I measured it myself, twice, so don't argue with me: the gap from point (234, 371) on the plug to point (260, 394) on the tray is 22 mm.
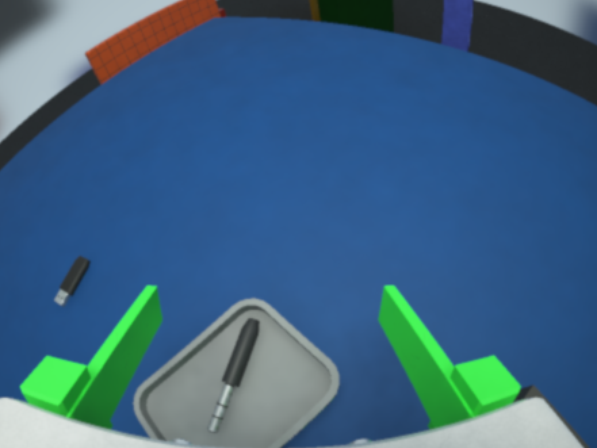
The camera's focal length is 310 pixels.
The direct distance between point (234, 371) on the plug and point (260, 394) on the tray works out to 22 mm.
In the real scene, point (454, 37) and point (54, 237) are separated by 1690 mm, point to point.
